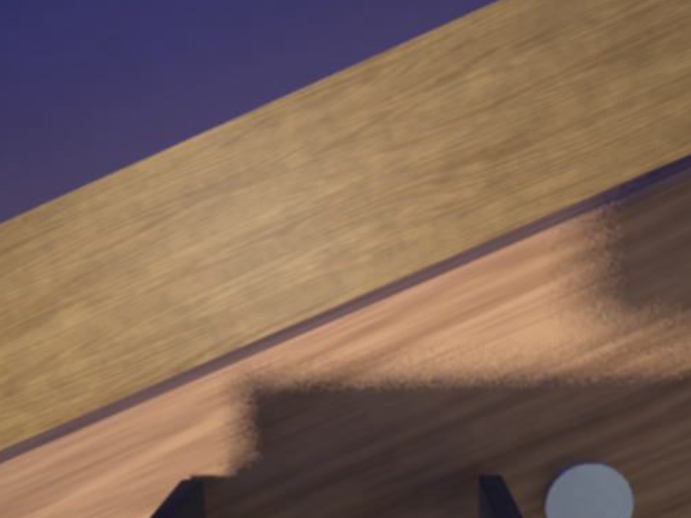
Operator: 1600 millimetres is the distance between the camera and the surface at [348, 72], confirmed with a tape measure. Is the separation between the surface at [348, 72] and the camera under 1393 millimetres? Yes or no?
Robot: no
